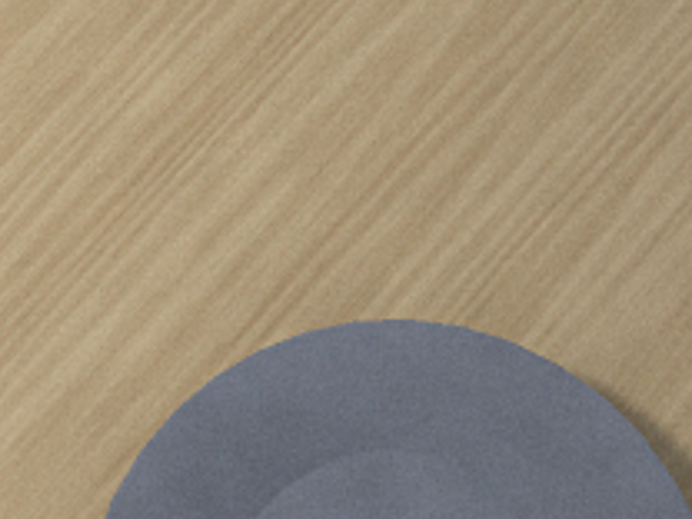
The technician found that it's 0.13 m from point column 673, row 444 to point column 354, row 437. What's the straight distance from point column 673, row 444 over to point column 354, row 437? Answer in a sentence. The 3D distance between point column 673, row 444 and point column 354, row 437 comes to 0.13 m.
